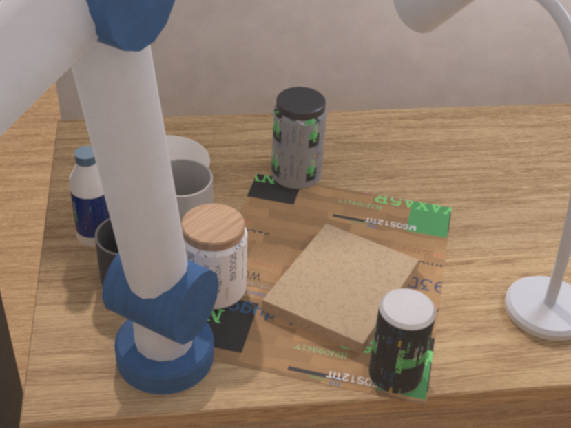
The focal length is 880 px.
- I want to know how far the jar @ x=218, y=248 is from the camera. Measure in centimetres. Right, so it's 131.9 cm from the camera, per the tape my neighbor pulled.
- 131.9 centimeters
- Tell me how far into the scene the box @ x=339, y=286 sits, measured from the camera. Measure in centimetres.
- 142.3 centimeters
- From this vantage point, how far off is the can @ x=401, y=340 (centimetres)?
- 121.2 centimeters
